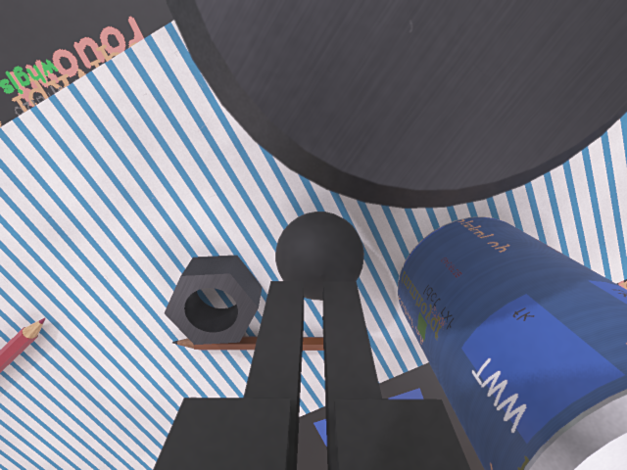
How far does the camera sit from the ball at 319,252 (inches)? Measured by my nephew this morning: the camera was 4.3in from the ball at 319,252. It's 4.3in, as stated.
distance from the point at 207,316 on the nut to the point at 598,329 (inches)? Straight line: 5.1in.
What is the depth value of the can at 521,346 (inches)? The camera is 3.1in from the can at 521,346.
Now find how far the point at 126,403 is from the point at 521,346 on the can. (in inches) It comes to 7.1in.
